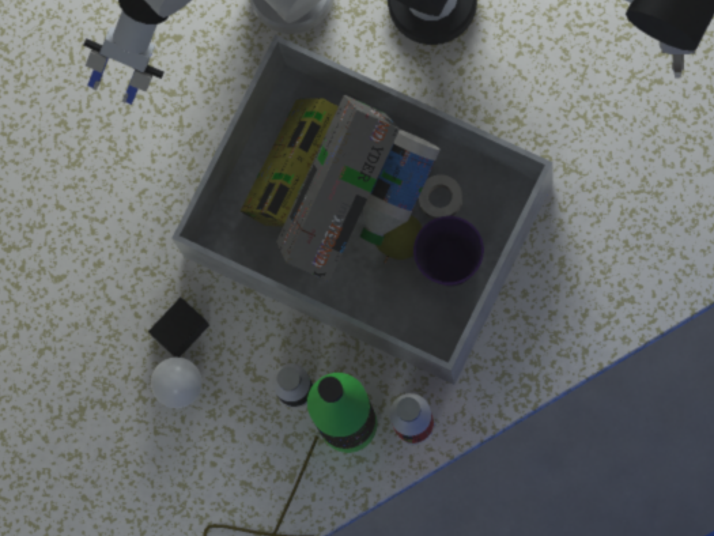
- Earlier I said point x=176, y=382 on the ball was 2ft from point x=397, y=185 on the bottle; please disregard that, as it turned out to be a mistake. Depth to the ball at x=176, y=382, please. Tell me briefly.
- Approximately 12.6ft.
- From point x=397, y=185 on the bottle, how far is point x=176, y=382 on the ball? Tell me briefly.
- About 1.3ft.
